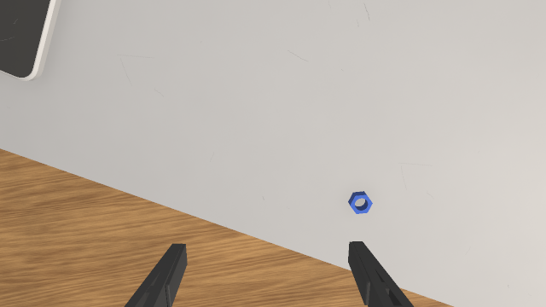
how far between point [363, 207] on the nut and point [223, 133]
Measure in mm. 104 mm
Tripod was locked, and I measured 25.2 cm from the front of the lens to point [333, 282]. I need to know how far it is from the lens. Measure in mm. The camera is 252 mm from point [333, 282].
